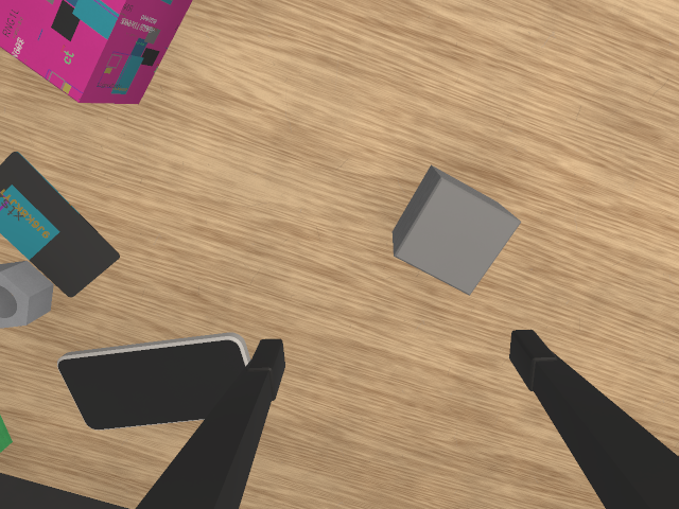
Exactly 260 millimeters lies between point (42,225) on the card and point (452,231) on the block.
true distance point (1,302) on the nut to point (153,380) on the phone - 111 millimeters
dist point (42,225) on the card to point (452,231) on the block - 260 millimeters
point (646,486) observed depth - 73 millimeters
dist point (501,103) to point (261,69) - 135 millimeters
